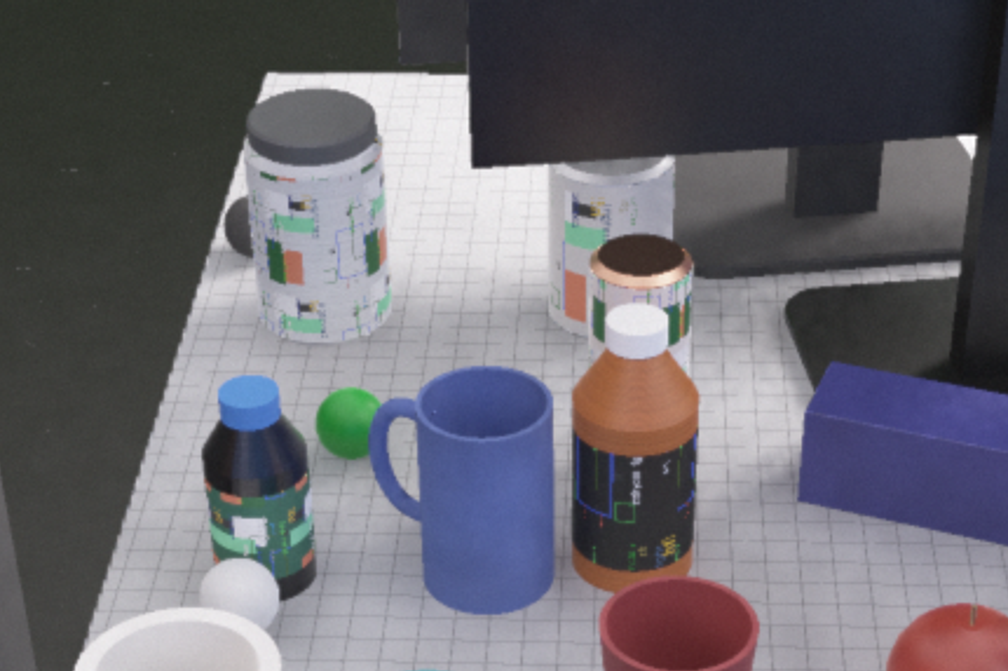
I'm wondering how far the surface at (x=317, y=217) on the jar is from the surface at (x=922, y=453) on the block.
roughly 0.373 m
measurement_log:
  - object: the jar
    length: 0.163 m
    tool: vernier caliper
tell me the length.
You said it's 0.163 m.
